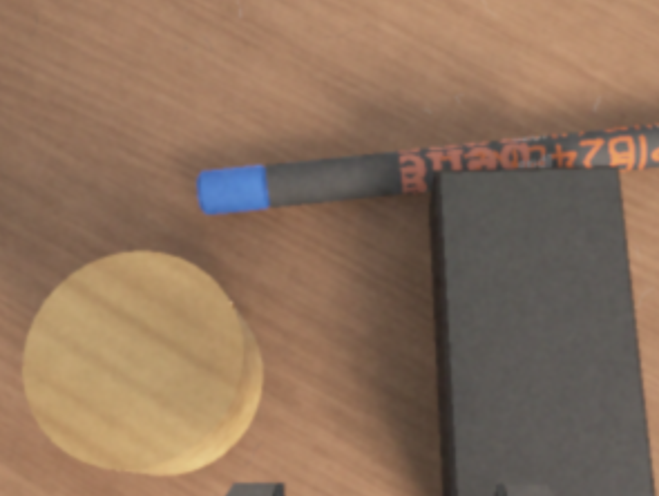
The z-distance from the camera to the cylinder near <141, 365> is 165 mm.
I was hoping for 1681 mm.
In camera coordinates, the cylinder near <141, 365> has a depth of 165 mm.
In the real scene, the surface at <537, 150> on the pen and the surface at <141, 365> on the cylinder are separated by 93 mm, point to point.
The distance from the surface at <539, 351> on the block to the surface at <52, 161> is 116 mm.
